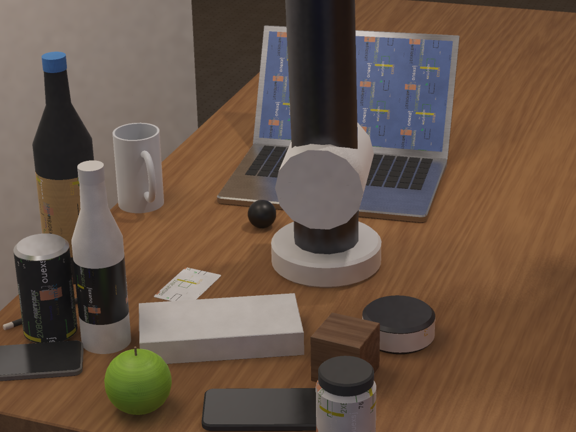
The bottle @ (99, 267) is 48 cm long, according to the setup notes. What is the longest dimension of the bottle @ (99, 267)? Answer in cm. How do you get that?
Real size = 48.0 cm (given)
Answer: 48.0 cm
